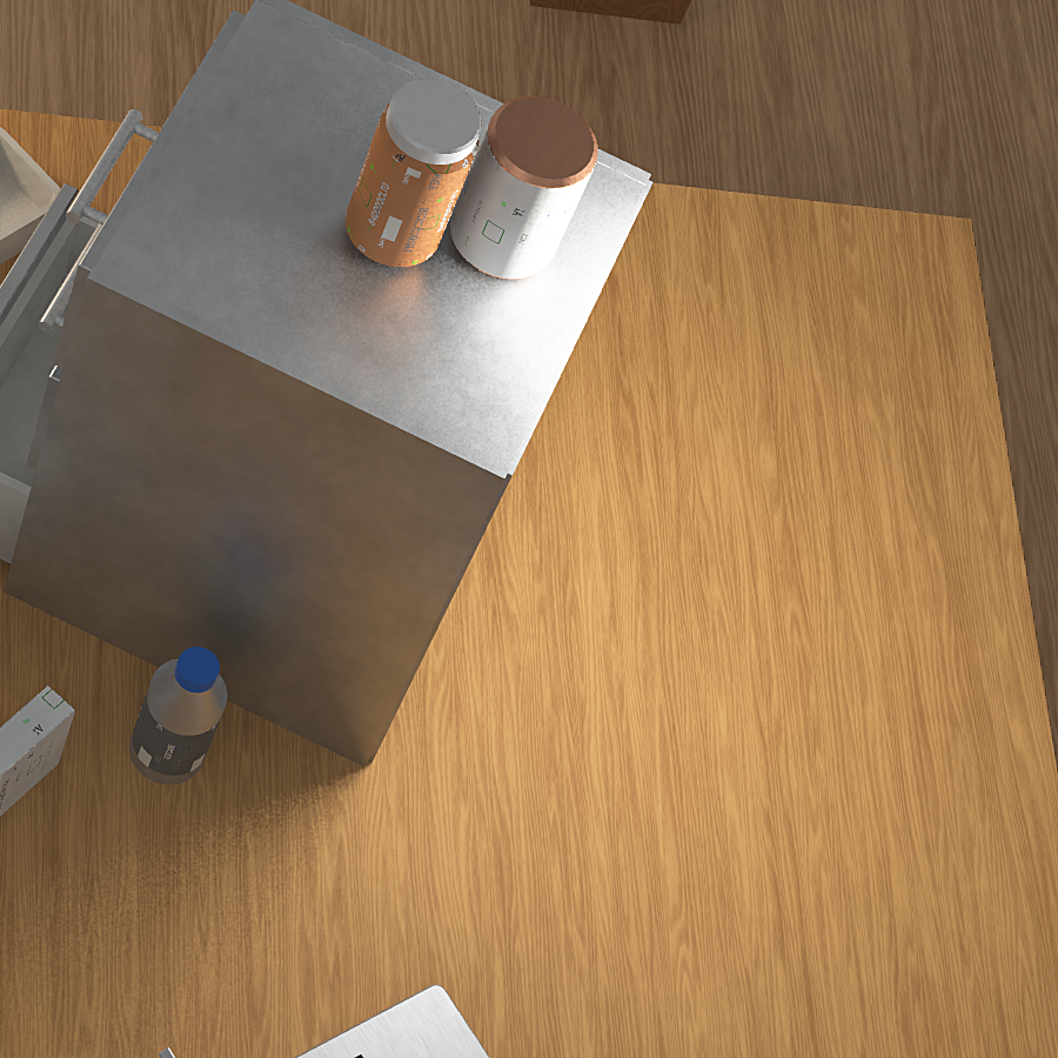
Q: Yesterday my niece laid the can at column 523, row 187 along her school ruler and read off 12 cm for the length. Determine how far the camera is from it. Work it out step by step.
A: Actual size ≈ 12.0 cm (as stated)
Edges: (483, 272), (560, 103)
Apparent size = √((560 − 483)² + (272 − 103)²) = 186 px
Focal length ≈ 3400 px
Distance = focal length × actual size ÷ apparent size = 3400 × 12.0 ÷ 186 = 219.4 cm
